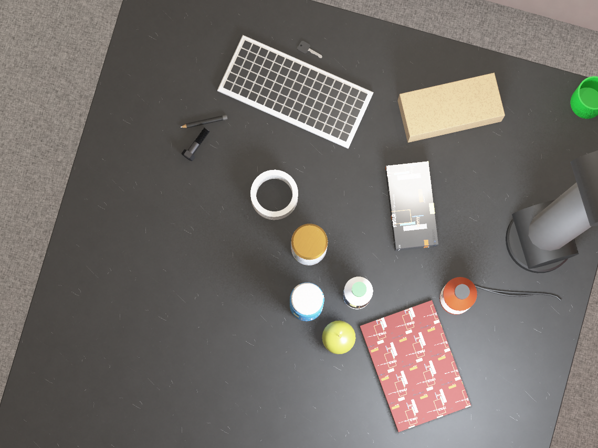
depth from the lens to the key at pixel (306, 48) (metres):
4.01
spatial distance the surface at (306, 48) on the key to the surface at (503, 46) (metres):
1.07
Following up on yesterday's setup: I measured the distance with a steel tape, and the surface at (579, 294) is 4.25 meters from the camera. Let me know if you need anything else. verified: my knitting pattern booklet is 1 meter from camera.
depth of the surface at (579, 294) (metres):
4.25
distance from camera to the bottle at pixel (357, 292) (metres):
4.11
